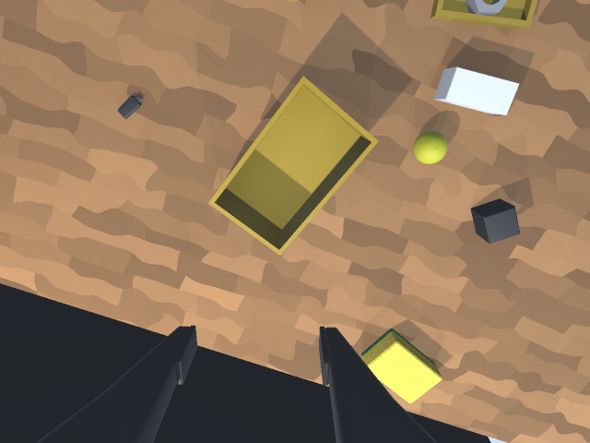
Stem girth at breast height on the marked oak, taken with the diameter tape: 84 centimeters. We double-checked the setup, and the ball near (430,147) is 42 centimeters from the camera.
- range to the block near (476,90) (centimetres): 40
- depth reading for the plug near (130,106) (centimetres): 44
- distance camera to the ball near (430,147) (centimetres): 42
